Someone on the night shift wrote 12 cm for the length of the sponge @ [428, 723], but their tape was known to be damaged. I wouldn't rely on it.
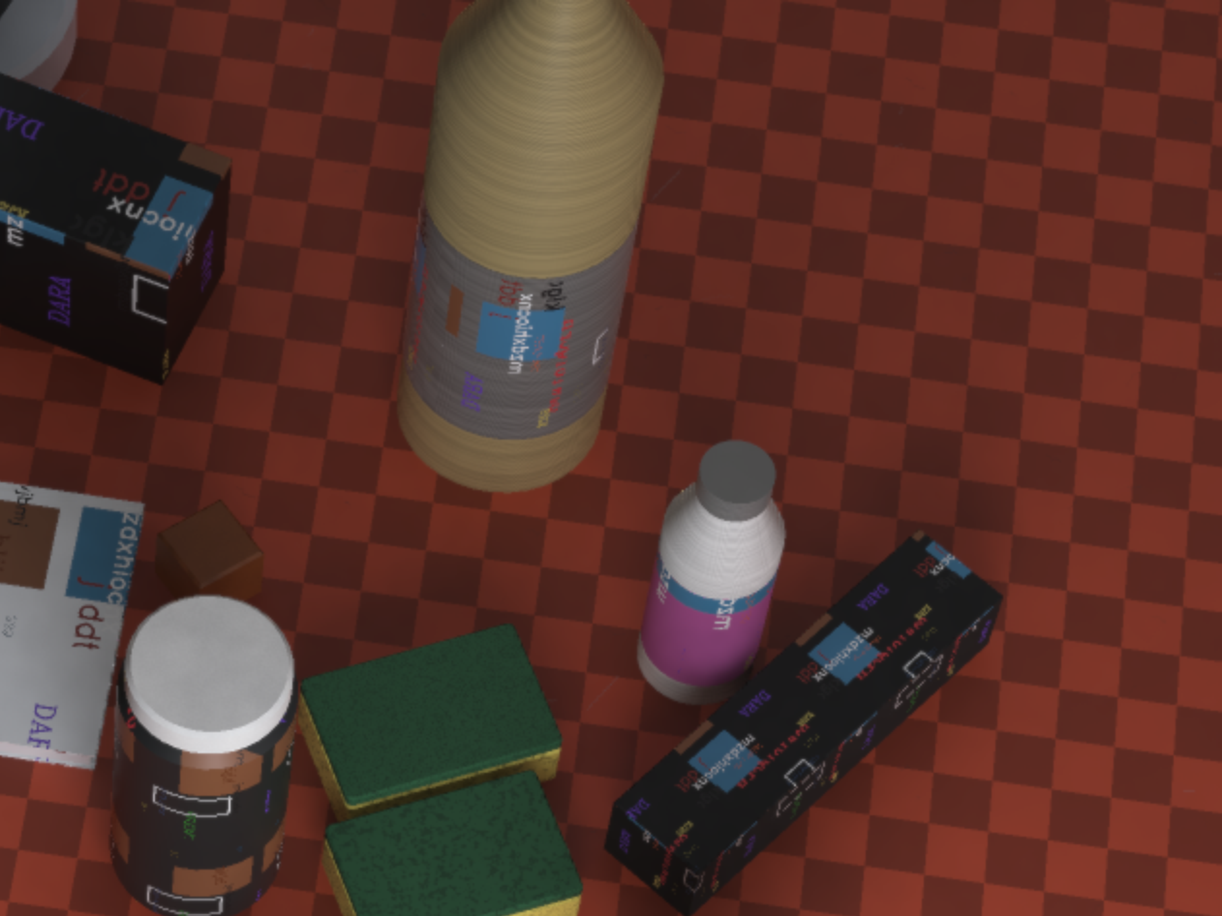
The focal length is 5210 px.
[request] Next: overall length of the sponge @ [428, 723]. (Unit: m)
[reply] About 0.1 meters, I think.
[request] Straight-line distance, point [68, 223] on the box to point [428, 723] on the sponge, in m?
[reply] Somewhere around 0.26 meters.
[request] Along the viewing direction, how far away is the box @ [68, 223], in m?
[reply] 2.18 meters, roughly.
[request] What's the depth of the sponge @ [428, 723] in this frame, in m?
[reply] Roughly 2.12 meters from the viewpoint.
